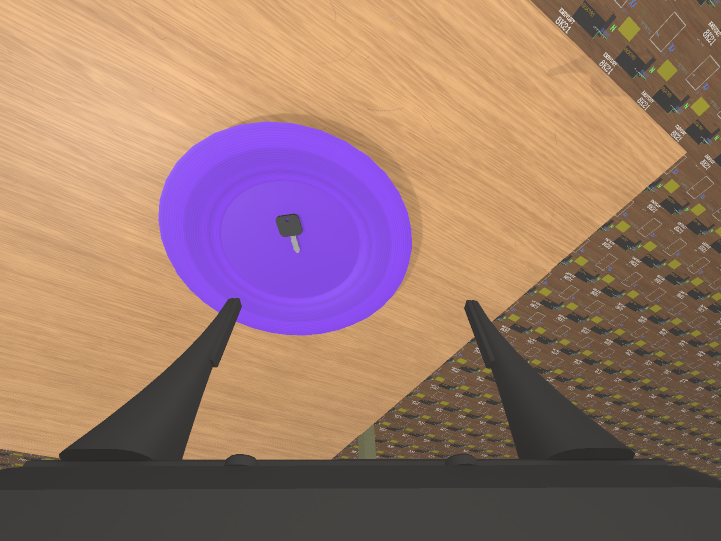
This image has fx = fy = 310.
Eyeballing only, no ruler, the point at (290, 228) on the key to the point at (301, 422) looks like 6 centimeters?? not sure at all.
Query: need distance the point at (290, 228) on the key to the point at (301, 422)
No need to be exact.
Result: It's about 41 centimeters.
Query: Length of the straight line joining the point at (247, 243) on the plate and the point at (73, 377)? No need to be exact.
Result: I'd say 39 centimeters.
